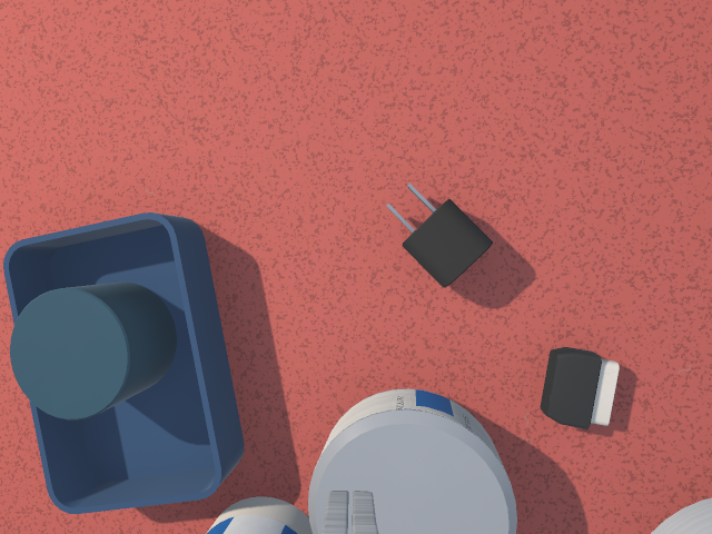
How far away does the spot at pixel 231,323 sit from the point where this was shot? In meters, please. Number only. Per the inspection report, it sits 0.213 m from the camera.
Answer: 0.213
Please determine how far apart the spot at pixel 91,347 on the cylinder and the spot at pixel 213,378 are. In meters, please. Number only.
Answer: 0.052
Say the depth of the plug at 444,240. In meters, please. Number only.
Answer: 0.177
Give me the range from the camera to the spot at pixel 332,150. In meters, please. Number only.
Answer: 0.203
